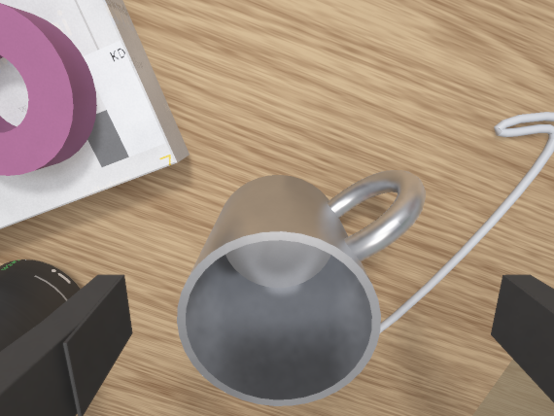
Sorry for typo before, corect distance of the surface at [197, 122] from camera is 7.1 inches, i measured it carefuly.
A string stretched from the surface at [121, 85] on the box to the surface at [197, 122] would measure 1.6 inches.
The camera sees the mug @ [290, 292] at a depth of 7.9 inches.
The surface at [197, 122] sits 7.1 inches from the camera.
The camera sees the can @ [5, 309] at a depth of 6.4 inches.
